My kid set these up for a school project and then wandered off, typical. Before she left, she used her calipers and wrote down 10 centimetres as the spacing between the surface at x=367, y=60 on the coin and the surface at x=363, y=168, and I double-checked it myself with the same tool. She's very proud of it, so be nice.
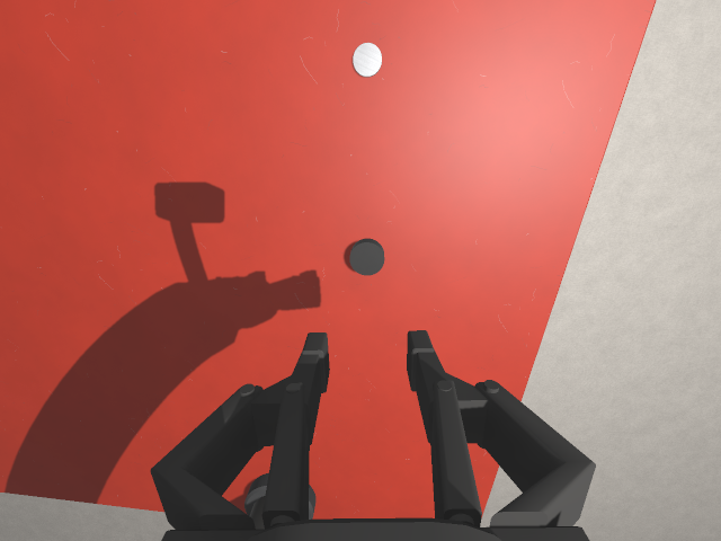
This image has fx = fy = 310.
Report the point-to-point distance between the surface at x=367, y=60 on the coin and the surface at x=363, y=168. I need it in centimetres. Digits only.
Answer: 10
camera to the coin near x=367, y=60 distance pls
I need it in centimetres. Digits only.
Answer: 30
